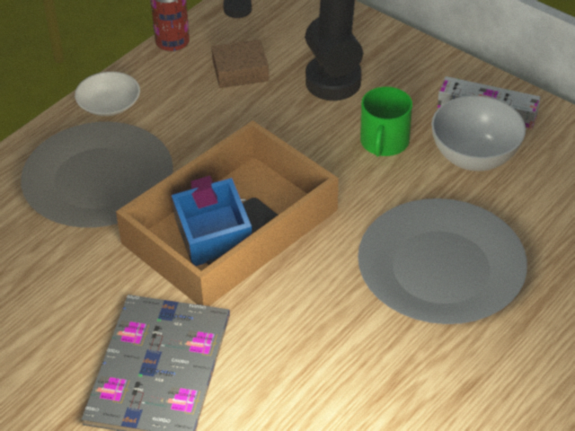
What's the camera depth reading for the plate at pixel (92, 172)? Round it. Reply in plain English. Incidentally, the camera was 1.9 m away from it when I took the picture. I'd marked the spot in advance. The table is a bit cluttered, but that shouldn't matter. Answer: It's 1.9 m away.
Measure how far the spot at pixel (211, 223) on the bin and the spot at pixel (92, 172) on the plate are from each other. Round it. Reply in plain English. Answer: 0.2 m
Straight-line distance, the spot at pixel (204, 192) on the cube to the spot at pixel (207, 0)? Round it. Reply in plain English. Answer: Straight line: 0.6 m.
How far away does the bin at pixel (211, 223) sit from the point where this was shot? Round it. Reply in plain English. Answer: 1.8 m.
